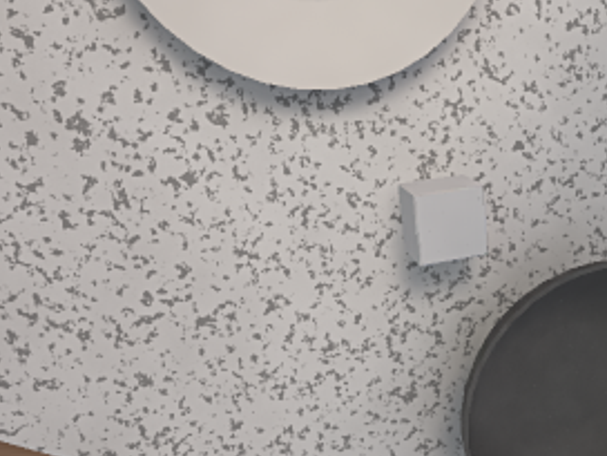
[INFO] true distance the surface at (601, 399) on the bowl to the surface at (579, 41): 23 cm
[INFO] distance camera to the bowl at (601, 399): 44.5 cm
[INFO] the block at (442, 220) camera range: 37.4 cm
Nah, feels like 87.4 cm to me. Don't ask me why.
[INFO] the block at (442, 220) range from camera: 37.4 cm
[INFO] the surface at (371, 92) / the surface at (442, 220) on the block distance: 8 cm
